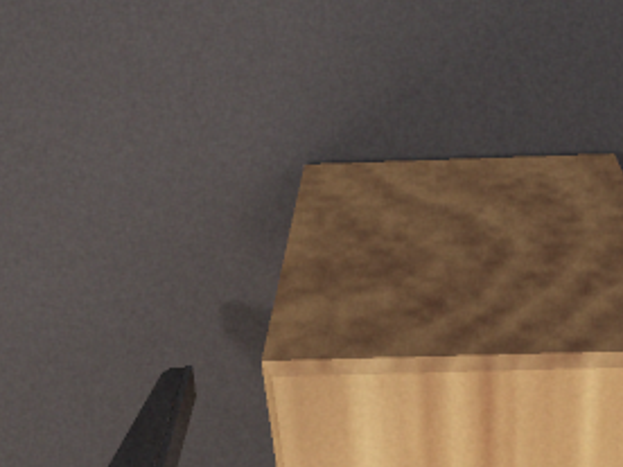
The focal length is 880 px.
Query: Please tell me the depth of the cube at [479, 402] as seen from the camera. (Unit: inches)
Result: 3.4 inches
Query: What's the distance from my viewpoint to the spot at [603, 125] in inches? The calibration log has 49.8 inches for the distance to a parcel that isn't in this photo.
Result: 4.4 inches
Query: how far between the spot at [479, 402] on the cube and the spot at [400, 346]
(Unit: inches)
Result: 0.4 inches
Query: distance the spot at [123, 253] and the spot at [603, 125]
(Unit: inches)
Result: 2.8 inches
